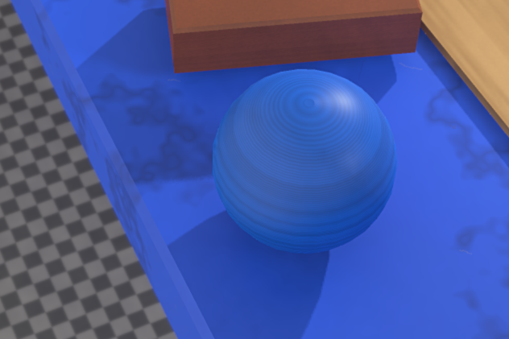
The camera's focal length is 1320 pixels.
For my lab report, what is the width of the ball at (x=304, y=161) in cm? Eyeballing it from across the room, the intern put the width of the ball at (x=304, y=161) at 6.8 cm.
3.8
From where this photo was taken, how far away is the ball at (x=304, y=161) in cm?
26.6
